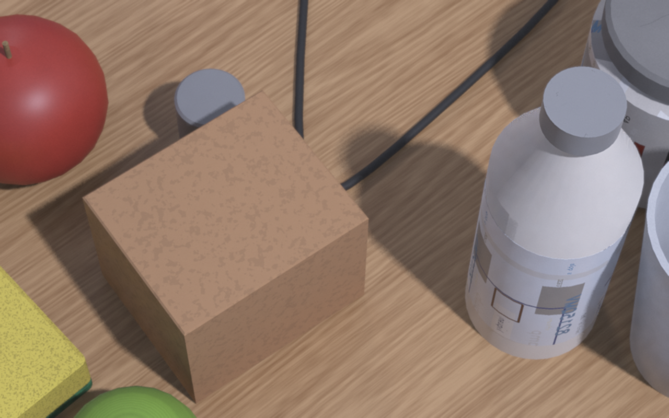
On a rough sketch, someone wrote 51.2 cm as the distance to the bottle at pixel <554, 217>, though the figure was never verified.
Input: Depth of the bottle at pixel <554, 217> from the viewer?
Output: ~61.7 cm
